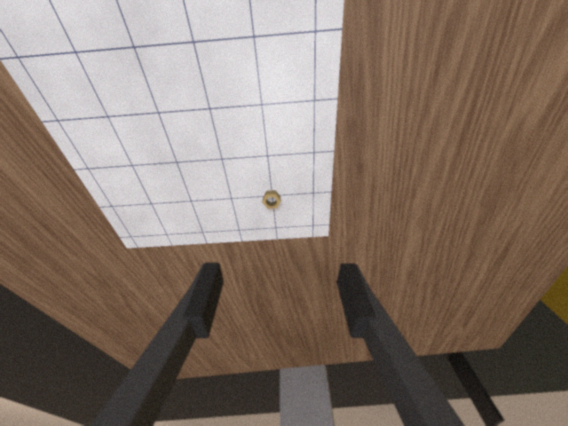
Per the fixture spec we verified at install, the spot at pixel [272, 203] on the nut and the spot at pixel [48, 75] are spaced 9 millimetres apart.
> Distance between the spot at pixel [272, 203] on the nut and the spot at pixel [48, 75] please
Roughly 189 millimetres. The 9 millimetres figure must have the wrong number or unit.
